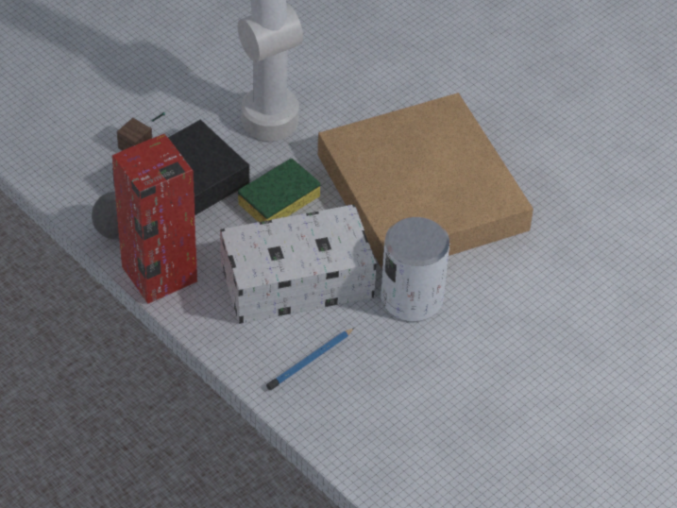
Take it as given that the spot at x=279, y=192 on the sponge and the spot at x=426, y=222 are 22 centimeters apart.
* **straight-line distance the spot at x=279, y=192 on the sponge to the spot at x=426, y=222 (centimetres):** 22
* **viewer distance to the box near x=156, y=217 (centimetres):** 210
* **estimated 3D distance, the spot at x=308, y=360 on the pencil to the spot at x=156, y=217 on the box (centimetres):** 24
